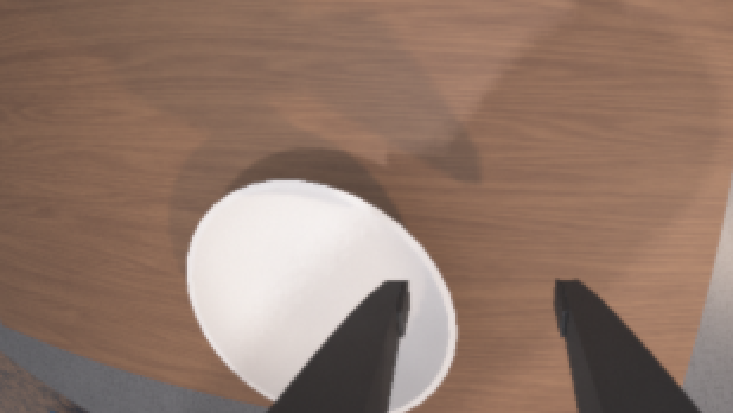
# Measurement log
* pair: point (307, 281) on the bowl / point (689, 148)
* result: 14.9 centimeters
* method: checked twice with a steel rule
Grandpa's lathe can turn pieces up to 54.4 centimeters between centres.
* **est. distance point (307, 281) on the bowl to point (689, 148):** 14.9 centimeters.
